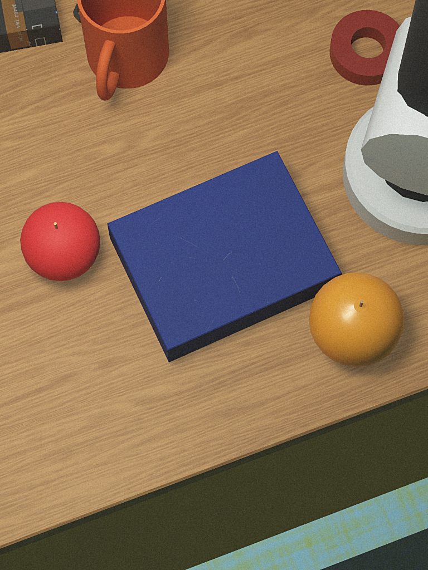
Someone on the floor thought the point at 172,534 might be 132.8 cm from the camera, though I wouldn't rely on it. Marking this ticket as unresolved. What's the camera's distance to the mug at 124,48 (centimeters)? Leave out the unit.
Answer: 123.4
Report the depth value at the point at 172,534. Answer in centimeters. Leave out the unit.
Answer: 183.9
